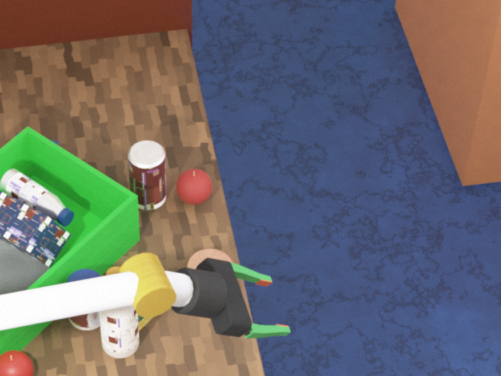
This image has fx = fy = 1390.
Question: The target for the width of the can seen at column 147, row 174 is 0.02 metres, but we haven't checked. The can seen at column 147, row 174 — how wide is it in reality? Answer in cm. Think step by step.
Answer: Depth ~ 246.0 cm
Endpoints: (129, 175), (165, 174)
Apparent size = sqrt((165 - 129)**2 + (175 - 174)**2) = 36 px
Real size = depth * apparent size / focal length = 246.0 * 36 / 1390 = 6.4 cm
